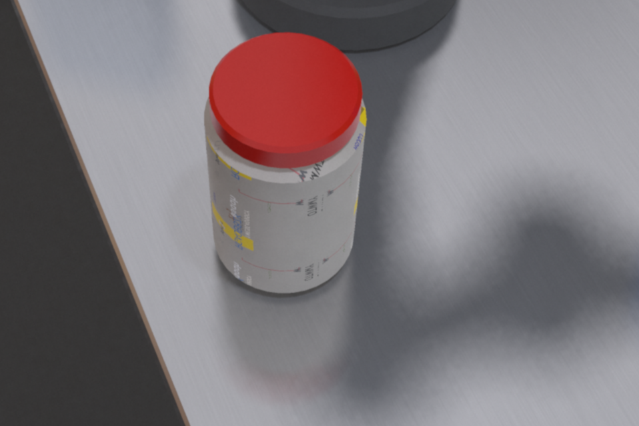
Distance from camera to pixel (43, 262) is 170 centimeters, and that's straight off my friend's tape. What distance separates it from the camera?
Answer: Depth: 170 centimeters.
